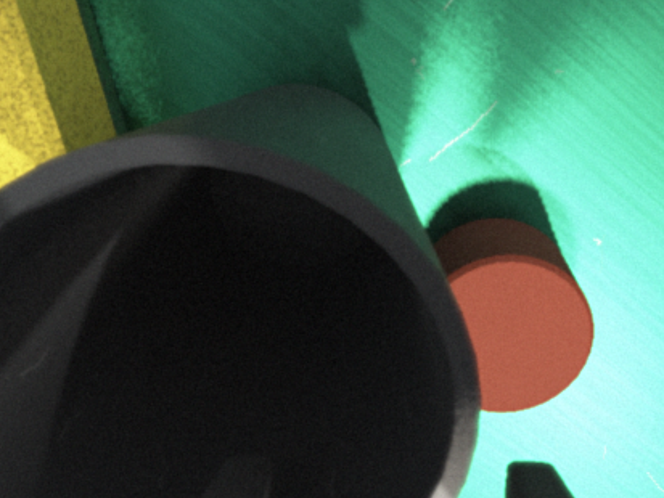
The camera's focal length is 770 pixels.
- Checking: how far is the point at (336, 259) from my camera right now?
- 7.4 inches.
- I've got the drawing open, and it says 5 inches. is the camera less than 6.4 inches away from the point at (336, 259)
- Yep.
